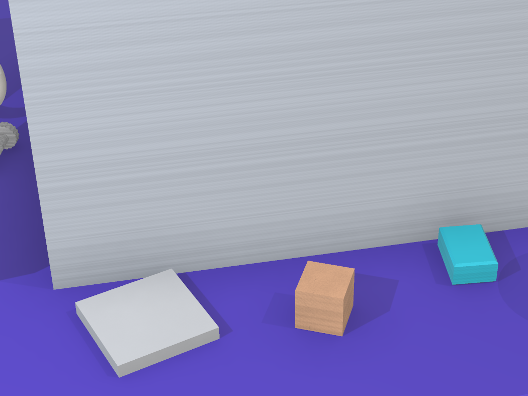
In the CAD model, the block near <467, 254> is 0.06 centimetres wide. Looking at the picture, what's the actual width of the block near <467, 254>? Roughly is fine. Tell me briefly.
That 0.06 centimetres doesn't fit this picture. I'd estimate 3 centimetres.

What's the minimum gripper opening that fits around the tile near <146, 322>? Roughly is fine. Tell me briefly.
Around 6 centimetres, I'd say.

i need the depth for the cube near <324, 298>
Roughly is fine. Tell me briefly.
The depth is 65 centimetres.

